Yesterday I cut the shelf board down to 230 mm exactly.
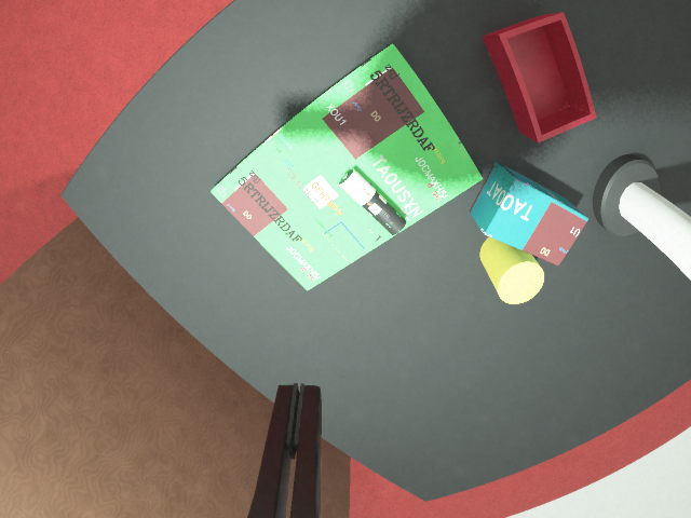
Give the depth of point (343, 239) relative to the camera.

326 mm.

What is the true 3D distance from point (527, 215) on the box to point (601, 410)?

541 mm.

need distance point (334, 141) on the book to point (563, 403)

556 mm.

